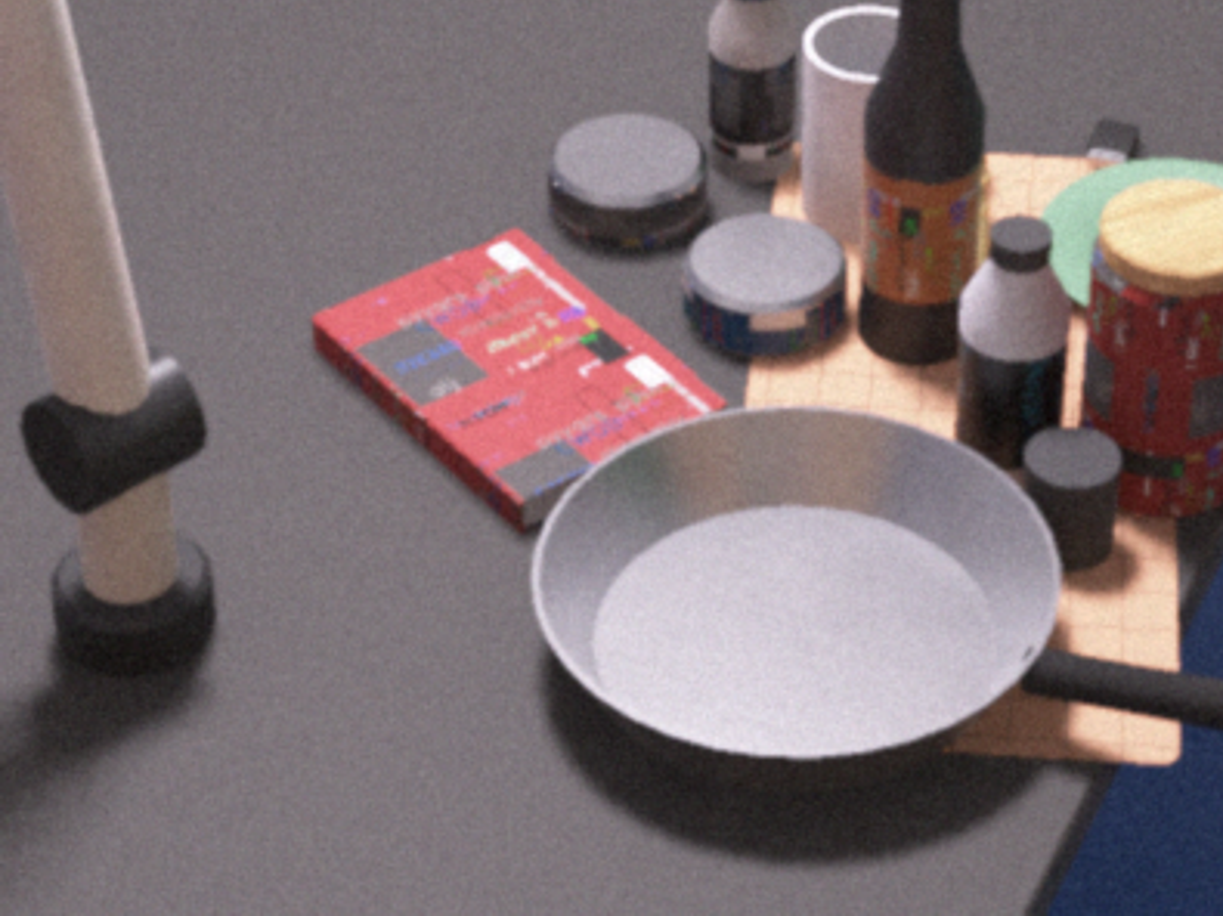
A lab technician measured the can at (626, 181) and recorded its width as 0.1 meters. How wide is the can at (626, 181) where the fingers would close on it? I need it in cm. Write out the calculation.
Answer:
Actual size = 10.0 cm (as stated)
There's nothing to calculate: the width is 10.0 cm.
